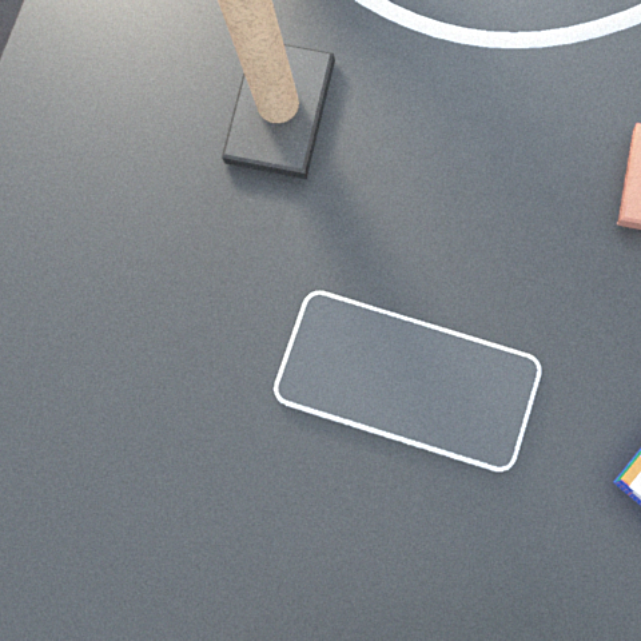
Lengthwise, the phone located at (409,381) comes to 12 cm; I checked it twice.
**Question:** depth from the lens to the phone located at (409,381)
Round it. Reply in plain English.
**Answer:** That's 51 cm.

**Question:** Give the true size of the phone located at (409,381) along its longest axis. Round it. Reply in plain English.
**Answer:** You said it's 12 cm.

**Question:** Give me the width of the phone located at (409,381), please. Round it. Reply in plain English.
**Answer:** 6 cm wide.

